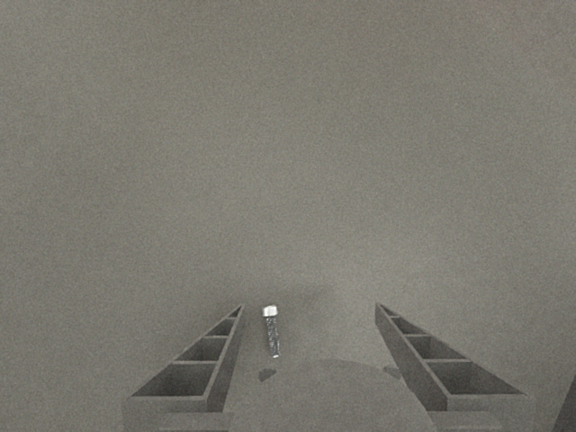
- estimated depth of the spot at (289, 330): 0.183 m
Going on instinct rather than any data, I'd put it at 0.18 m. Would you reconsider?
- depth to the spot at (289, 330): 0.183 m
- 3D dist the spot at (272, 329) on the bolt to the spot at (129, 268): 0.095 m
